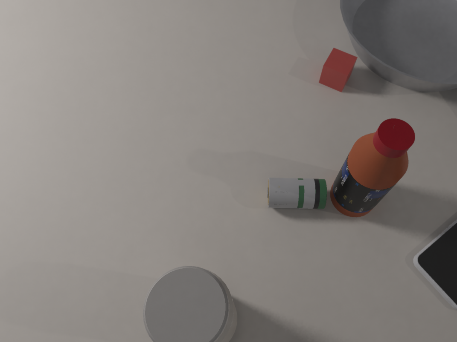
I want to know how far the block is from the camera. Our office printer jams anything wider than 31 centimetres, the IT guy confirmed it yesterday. 44.7 centimetres
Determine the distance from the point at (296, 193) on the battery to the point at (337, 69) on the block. 17.3 centimetres
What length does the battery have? 6.2 centimetres
